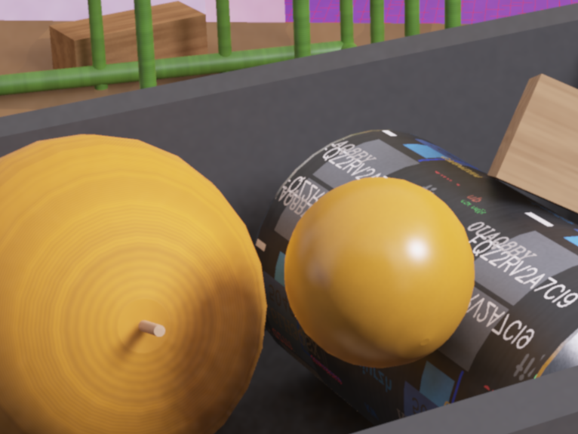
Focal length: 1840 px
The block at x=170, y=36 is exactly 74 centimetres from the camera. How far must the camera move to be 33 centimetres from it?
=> 41 centimetres
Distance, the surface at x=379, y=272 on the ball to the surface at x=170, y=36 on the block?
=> Roughly 38.8 centimetres
